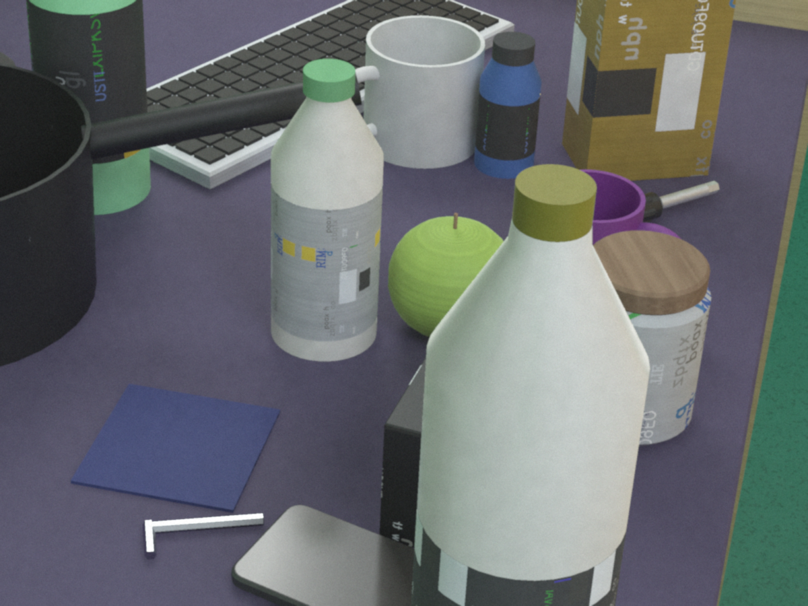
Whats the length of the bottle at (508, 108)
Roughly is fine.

Approx. 11 cm

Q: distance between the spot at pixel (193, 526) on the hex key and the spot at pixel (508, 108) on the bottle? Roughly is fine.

Approx. 44 cm

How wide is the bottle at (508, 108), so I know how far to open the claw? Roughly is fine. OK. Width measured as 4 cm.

4 cm

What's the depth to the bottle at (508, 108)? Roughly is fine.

Approx. 114 cm

